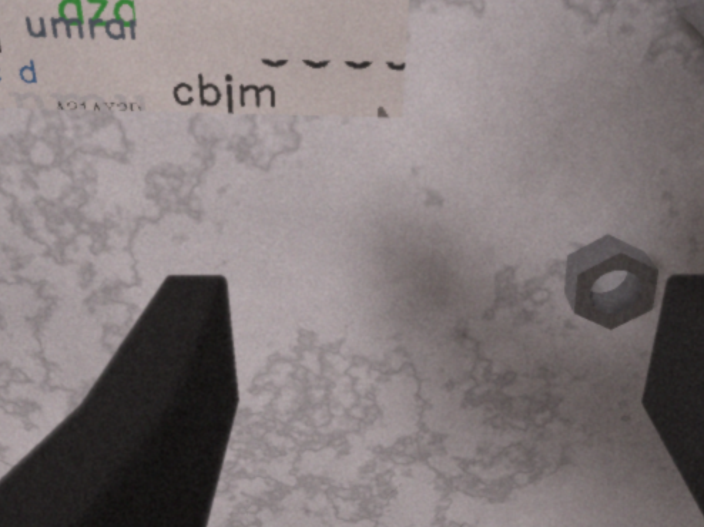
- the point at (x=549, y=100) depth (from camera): 16.6 cm
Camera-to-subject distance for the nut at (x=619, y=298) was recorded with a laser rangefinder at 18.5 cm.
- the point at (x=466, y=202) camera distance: 17.8 cm
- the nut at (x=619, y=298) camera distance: 18.5 cm
